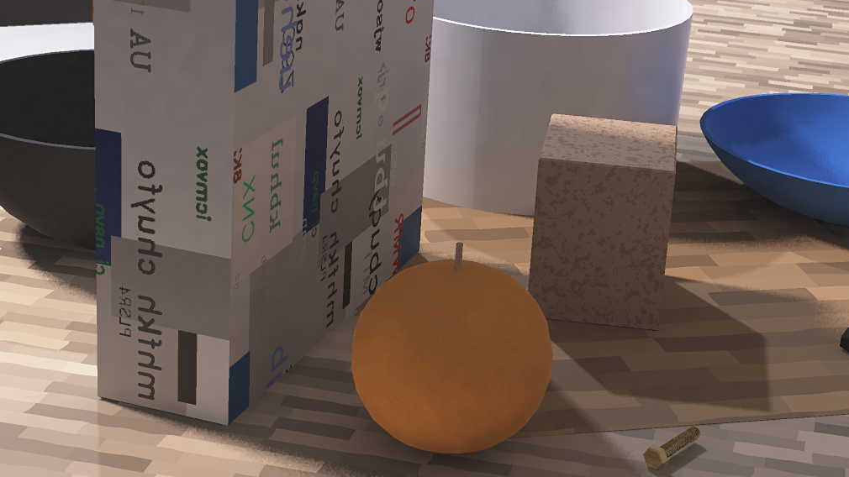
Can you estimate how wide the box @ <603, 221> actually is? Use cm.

~5.7cm

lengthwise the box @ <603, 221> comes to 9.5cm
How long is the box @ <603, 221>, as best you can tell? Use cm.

9.5cm

